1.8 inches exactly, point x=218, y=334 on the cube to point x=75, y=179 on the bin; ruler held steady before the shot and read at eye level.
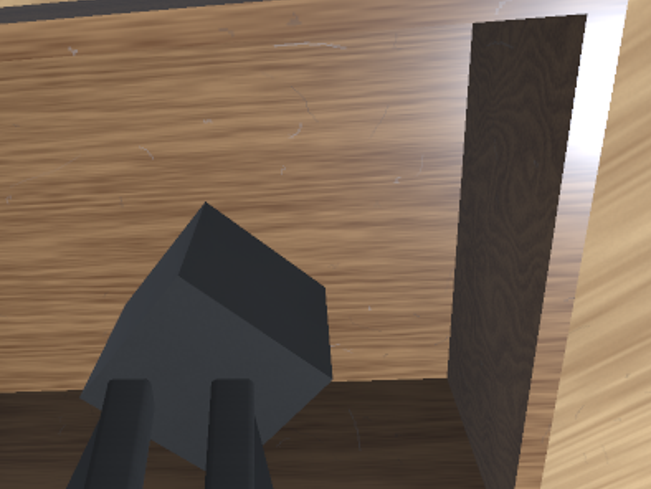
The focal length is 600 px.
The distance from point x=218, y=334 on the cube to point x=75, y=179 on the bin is 1.8 inches.
